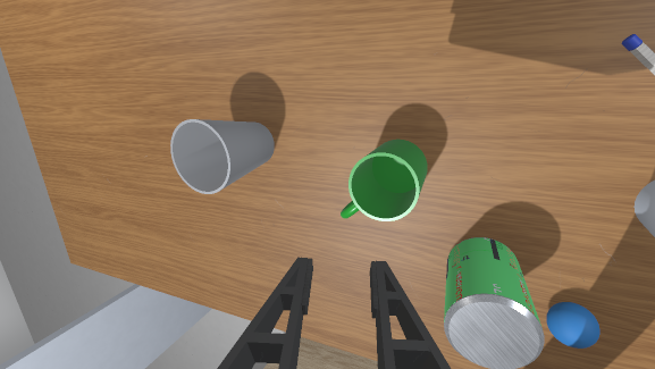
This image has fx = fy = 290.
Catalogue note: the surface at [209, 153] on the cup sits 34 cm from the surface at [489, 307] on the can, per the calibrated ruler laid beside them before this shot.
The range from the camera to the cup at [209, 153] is 37 cm.
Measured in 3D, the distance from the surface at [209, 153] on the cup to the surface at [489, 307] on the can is 34 cm.
